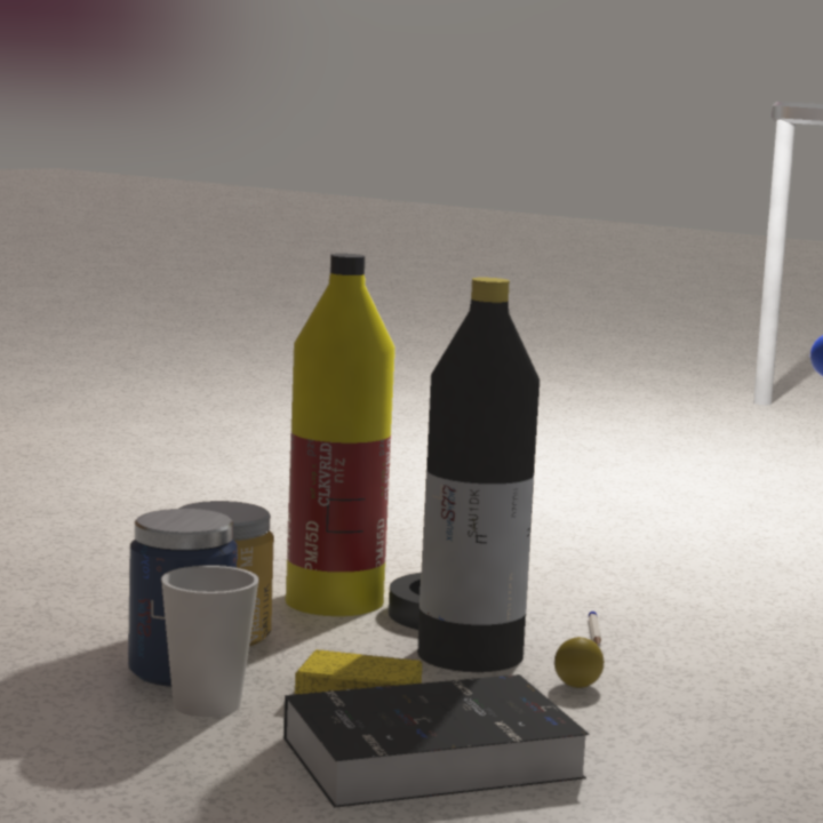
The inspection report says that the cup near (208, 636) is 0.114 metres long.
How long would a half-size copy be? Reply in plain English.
Going by the figure you gave, it's 0.057 metres.
